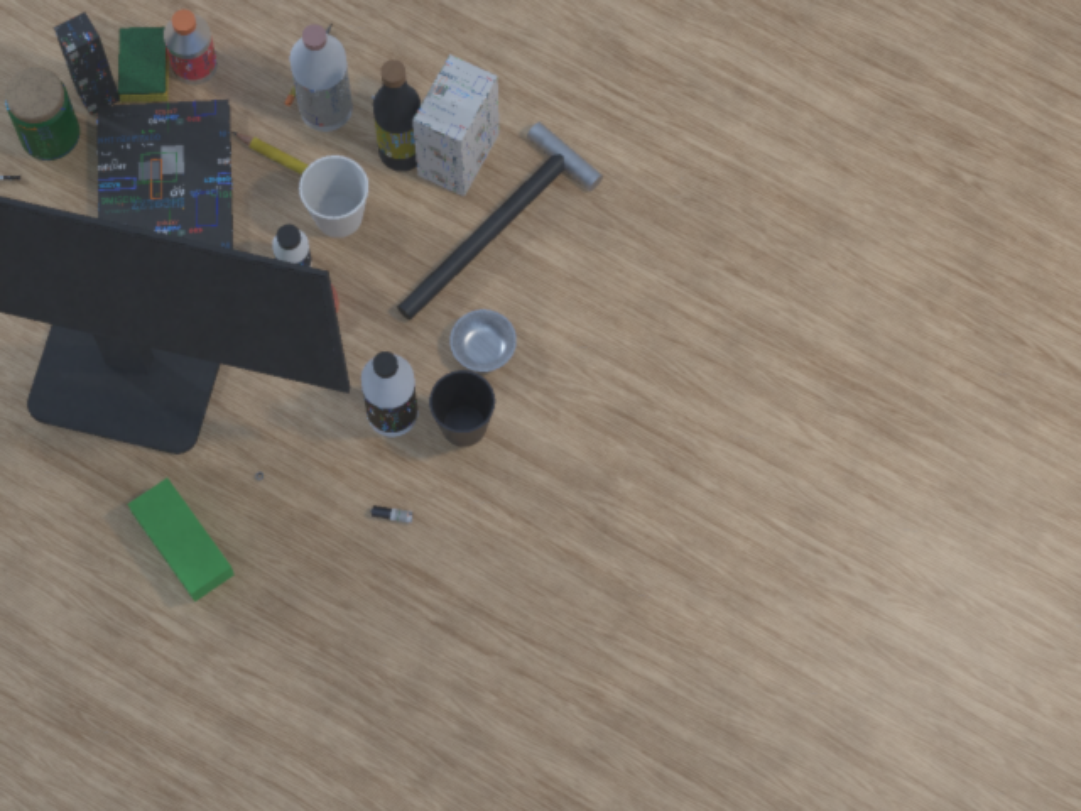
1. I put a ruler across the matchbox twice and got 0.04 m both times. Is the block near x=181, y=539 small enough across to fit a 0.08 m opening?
Yes
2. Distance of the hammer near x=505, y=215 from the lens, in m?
Approximately 3.55 m
